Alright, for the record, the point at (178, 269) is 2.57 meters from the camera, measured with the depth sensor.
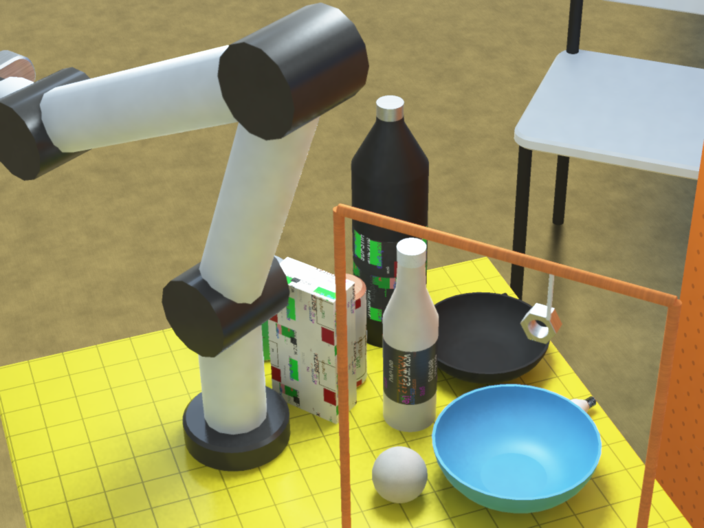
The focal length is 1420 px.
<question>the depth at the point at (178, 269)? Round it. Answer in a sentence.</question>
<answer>In camera coordinates, the point at (178, 269) has a depth of 2.57 meters.</answer>
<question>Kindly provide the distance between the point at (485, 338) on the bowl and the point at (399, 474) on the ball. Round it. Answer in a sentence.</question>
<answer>A straight line from the point at (485, 338) on the bowl to the point at (399, 474) on the ball would be 0.24 meters long.</answer>
